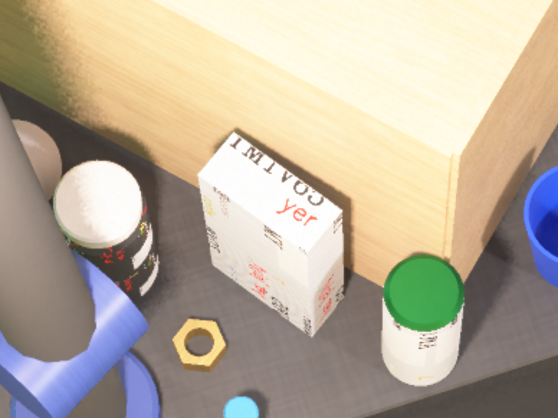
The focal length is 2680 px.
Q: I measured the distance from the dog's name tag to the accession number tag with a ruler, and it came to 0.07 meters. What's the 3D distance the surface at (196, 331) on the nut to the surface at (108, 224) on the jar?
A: Just about 0.14 meters.
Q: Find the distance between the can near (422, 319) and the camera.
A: I'd say 1.73 meters.
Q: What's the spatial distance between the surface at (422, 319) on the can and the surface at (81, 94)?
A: It's about 0.31 meters.
